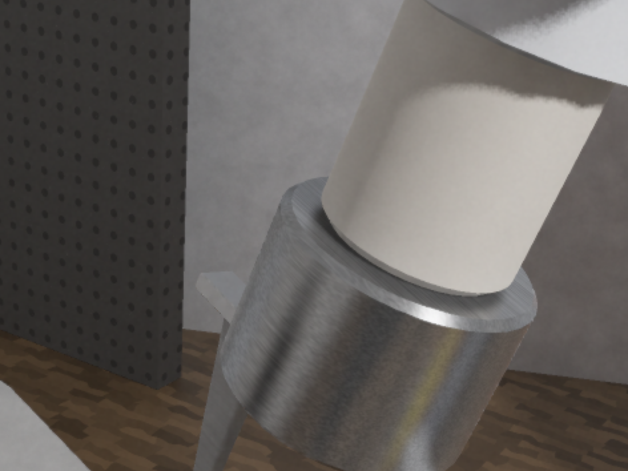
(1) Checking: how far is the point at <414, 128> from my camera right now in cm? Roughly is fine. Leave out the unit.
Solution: 27
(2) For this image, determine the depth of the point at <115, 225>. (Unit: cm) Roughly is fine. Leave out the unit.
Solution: 240
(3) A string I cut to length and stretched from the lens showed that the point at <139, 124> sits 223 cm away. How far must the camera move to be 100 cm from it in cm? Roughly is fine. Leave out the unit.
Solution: 123
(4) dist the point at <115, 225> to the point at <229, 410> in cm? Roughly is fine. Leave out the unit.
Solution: 203
